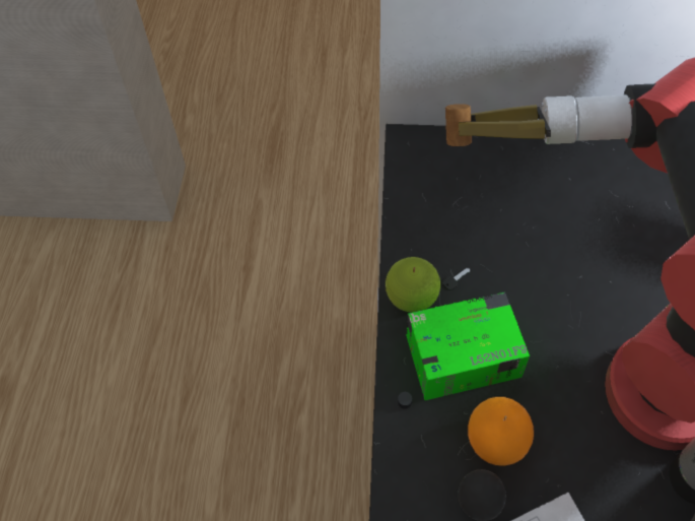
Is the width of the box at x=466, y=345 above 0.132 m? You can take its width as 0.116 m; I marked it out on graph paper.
No
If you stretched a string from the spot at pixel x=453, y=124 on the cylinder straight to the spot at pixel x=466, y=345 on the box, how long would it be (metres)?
I get 0.241 m.
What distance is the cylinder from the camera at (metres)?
The camera is 0.895 m from the cylinder.
